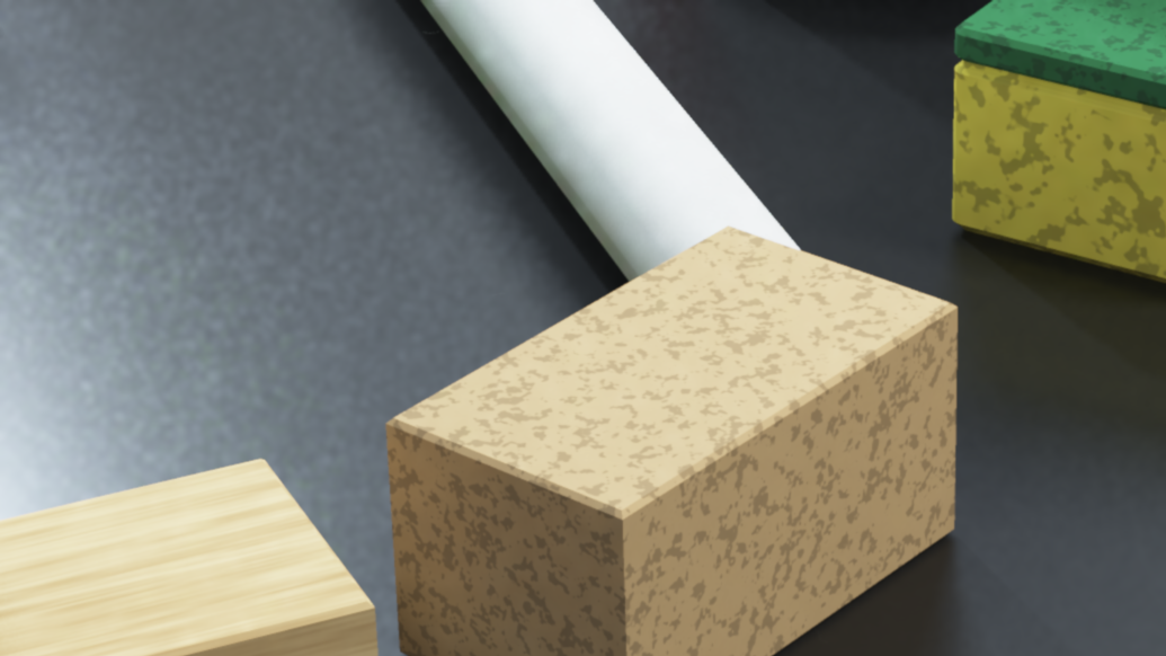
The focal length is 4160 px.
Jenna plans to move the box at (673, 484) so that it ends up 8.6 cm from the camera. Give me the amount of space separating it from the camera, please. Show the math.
Actual span ≈ 5.7 cm
Edges: (581, 309), (777, 651)
Apparent span = √((777 - 581)² + (651 - 309)²) = 394 px
Distance from the camera = focal length × actual span / apparent span = 4160 × 5.7 / 394 = 60.2 cm
